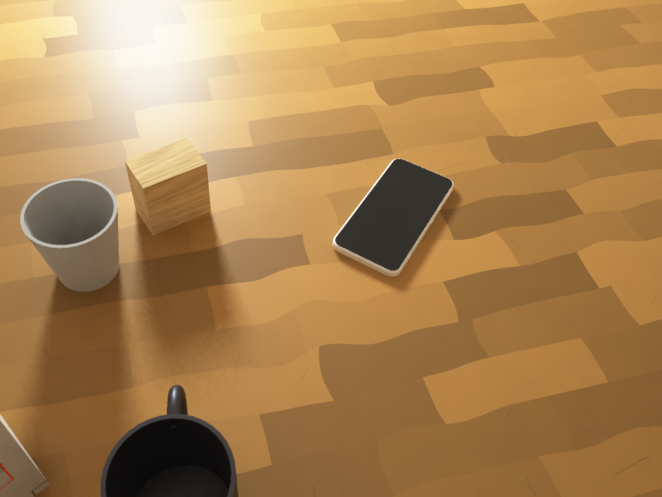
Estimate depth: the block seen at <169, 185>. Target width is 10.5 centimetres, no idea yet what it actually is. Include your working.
True span: about 7.5 cm
Edges: (134, 199), (206, 172)
Span in pixels = sqrt((206 - 134)^2 + (199 - 172)^2) = 77 px
Focal length: about 630 px
Distance from the camera = focal length * true span / span in pixels = 630 * 7.5 / 77 = 61.4 cm
